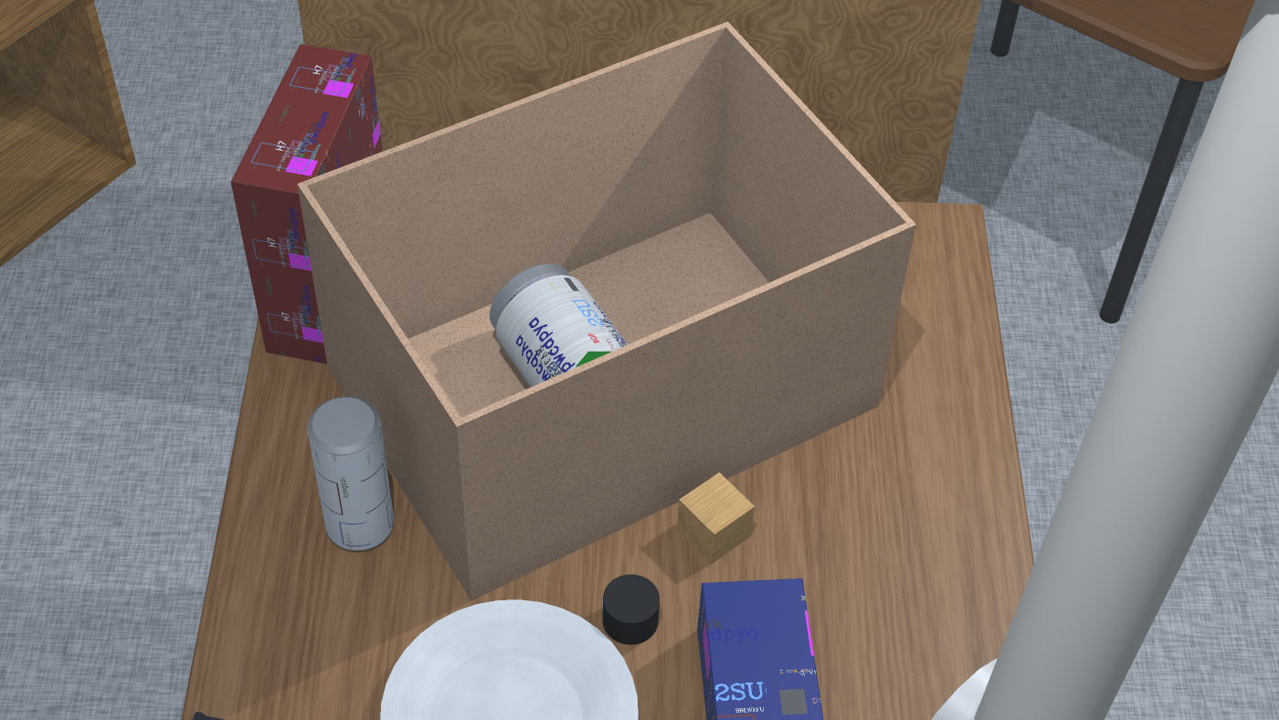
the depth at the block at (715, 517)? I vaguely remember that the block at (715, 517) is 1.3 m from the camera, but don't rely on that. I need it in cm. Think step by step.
True size ≈ 5.5 cm
Endpoints: (690, 542), (740, 492)
Size in the image = sqrt((740 - 690)^2 + (542 - 492)^2) = 71 px
Focal length ≈ 1830 px
Distance from the camera = focal length * true size / size in the image = 1830 * 5.5 / 71 = 141.8 cm
